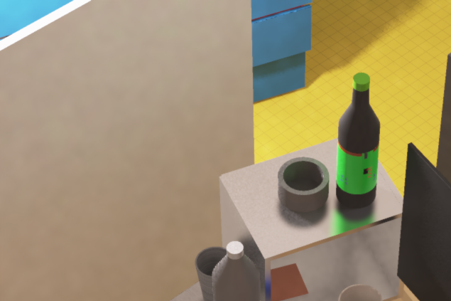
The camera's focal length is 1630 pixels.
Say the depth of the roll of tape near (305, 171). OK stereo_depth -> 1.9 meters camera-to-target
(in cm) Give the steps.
Depth = 190.0 cm (given)
No estimate is needed, so the answer is 190.0 cm.
